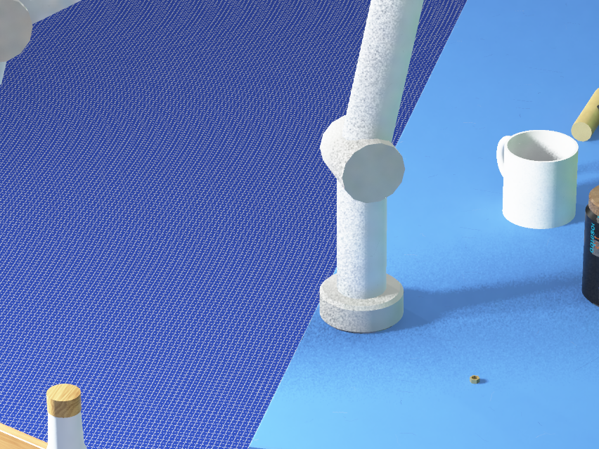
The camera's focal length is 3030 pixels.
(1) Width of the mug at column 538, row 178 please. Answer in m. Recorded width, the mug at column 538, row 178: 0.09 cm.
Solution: 0.09 cm can't be right. It looks like about 0.09 m.
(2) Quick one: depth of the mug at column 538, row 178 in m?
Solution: 3.56 m.
